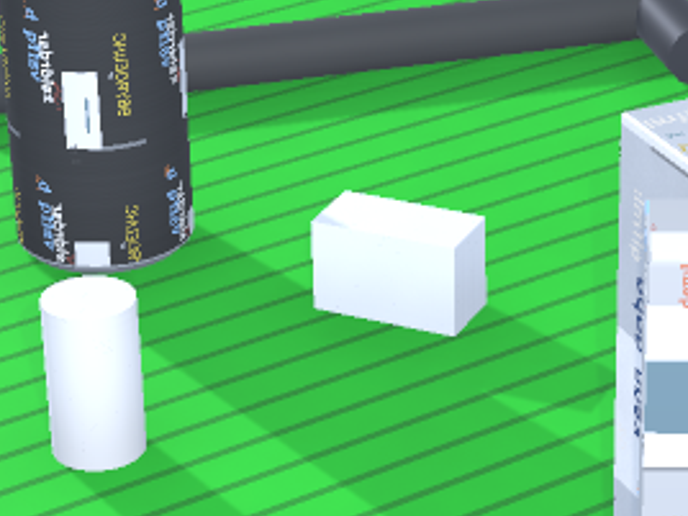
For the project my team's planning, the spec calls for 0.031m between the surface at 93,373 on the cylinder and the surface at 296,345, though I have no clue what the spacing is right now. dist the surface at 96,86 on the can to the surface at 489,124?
0.21m

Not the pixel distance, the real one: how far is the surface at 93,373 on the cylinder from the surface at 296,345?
0.11m

